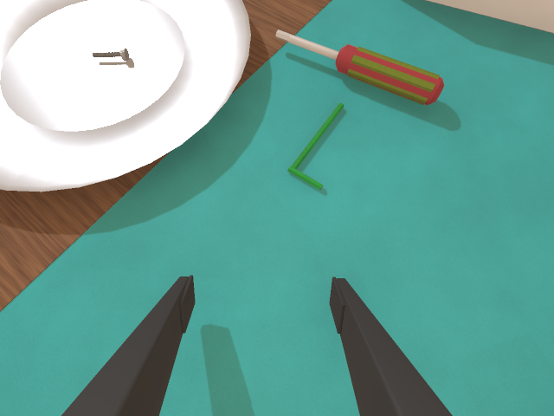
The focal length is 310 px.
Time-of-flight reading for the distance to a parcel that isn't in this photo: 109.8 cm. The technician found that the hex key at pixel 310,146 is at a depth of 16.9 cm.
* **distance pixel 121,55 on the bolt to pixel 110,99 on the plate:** 3 cm.
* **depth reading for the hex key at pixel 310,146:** 16.9 cm.
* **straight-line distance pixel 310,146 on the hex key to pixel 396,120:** 5.5 cm.
